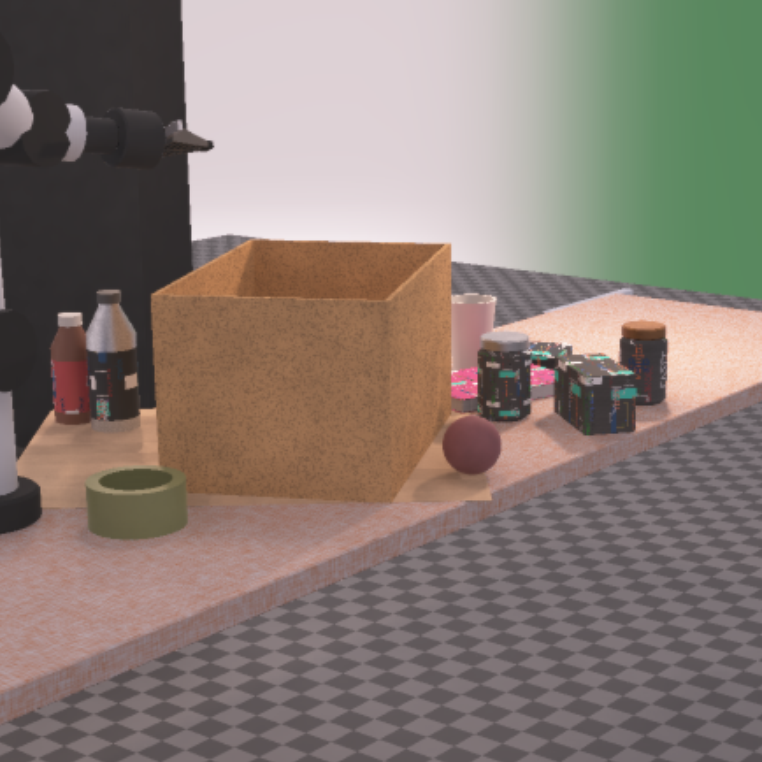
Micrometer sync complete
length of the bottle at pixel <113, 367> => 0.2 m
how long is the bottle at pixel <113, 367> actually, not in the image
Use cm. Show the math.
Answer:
Actual size = 20.0 cm (from the question)
No estimate is needed, so the answer is 20.0 cm.
